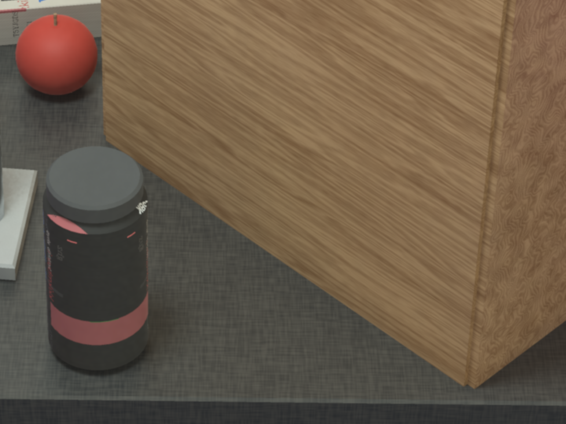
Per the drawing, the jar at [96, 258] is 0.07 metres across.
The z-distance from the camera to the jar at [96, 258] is 1.79 metres.
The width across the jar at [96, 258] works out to 0.07 metres.
